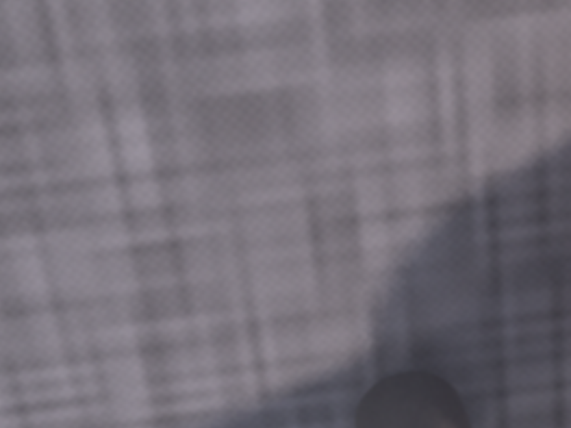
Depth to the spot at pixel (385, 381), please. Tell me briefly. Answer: 203 millimetres from the camera.
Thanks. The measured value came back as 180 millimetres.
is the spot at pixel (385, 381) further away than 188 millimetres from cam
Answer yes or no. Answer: no
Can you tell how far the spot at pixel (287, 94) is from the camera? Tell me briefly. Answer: 158 millimetres.
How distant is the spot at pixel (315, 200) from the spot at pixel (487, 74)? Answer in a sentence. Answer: I get 34 millimetres.
